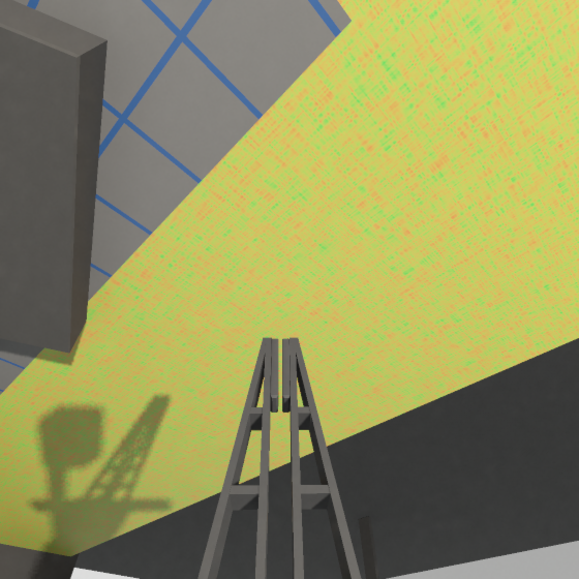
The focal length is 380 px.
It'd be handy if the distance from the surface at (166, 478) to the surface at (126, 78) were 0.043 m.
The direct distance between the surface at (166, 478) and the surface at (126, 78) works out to 0.406 m.
